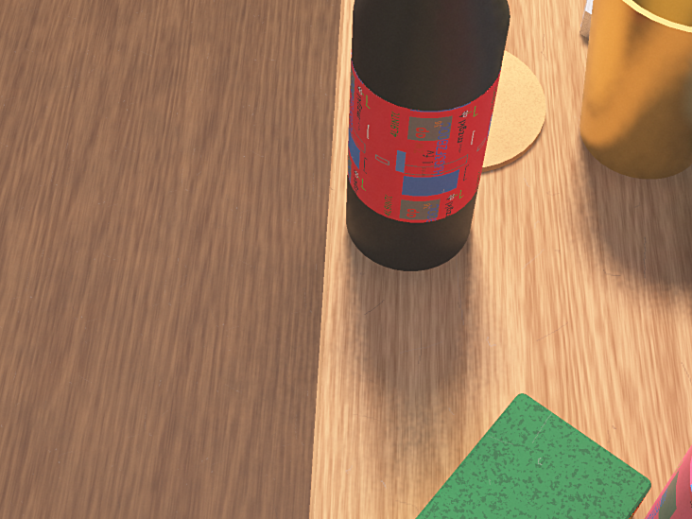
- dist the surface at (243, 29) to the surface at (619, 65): 1422 mm
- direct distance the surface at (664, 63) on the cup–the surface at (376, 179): 130 mm
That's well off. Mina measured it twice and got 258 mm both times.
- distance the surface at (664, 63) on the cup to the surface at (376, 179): 258 mm
